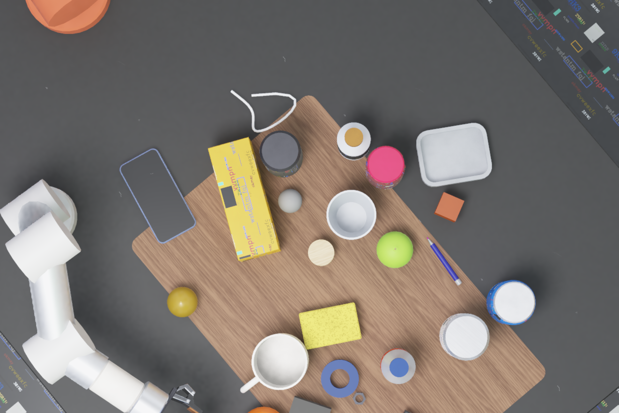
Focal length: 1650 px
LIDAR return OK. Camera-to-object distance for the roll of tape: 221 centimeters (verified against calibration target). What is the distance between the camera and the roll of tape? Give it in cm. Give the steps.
Distance from the camera ≈ 221.0 cm (given)
Answer: 221.0 cm
